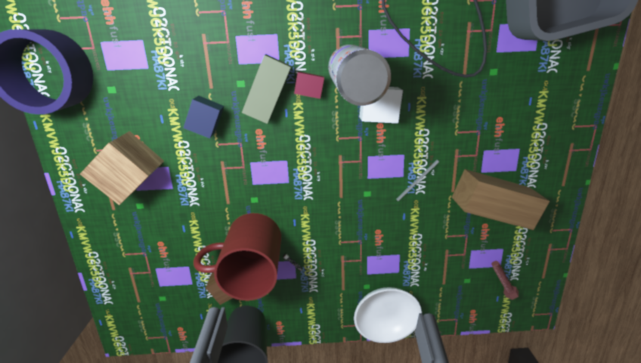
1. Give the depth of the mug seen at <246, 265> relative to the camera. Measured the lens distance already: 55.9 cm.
The depth is 55.9 cm.
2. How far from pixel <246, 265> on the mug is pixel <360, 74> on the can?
33.8 cm
